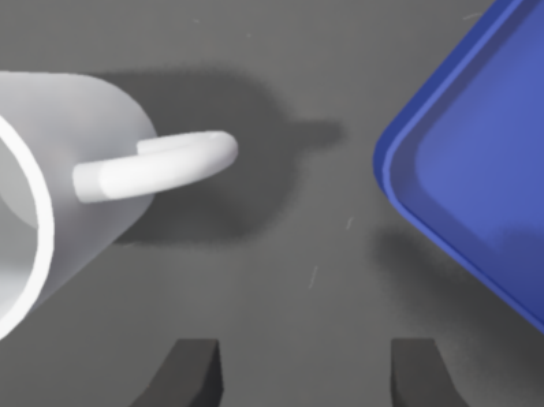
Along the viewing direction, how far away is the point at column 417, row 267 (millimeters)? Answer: 231
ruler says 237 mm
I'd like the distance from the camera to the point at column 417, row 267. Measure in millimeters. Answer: 237
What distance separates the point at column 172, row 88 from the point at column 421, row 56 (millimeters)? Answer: 102
